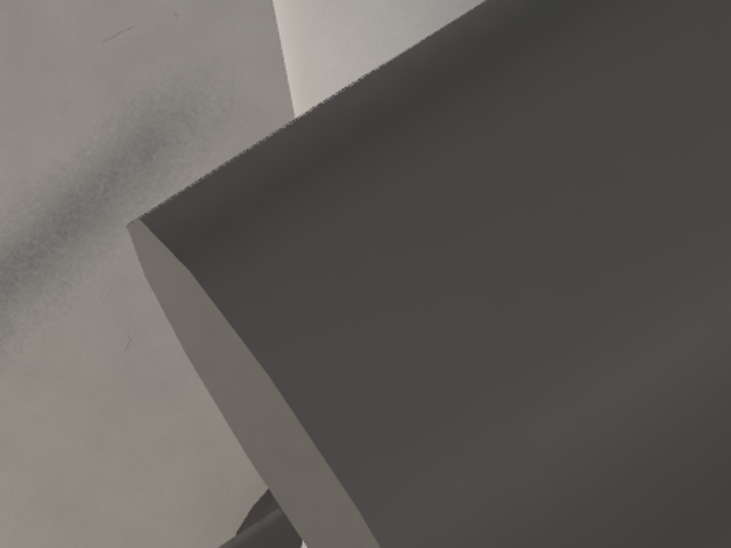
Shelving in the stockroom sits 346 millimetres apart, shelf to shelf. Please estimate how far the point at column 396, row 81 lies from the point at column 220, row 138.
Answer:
approximately 497 millimetres
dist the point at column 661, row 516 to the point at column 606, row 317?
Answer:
approximately 26 millimetres
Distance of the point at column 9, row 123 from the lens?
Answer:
approximately 750 millimetres
